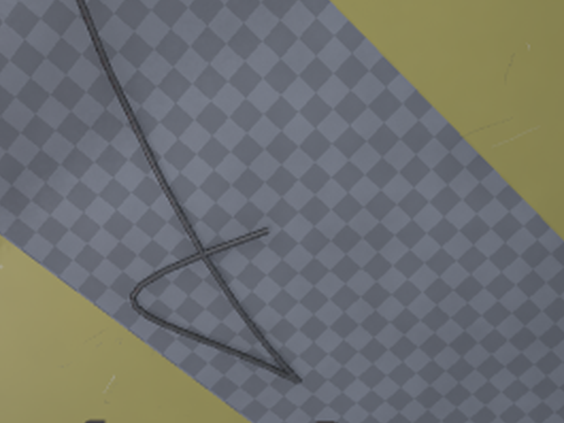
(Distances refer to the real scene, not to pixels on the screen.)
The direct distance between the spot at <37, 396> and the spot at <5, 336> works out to 0.054 metres.
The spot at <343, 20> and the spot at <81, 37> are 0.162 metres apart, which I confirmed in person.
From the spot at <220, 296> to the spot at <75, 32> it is 0.202 metres.
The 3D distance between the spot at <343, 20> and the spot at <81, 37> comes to 0.162 metres.
